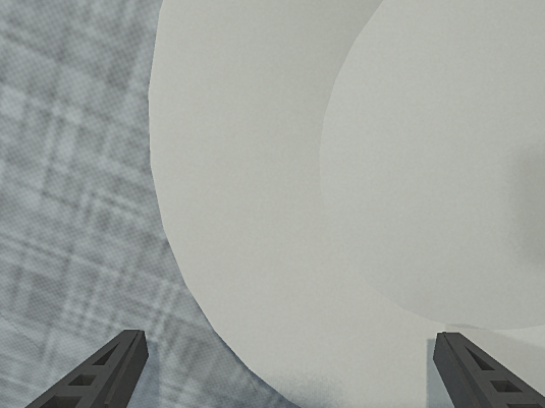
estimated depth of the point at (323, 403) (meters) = 0.13
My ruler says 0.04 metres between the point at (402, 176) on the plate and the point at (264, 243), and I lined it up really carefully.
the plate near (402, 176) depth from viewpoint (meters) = 0.11
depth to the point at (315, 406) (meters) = 0.12
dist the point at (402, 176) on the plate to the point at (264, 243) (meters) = 0.04
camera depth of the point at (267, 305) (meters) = 0.11
